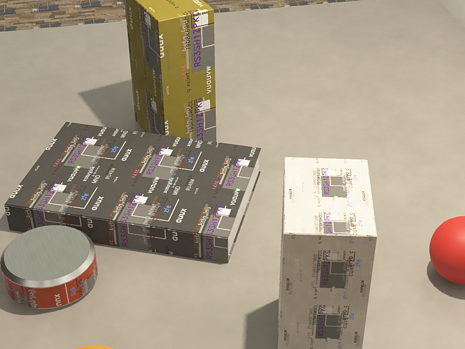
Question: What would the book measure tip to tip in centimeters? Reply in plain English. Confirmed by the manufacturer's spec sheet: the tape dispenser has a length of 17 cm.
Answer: 23.2 cm.

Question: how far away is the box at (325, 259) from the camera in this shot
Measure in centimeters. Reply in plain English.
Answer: 61 cm from the camera.

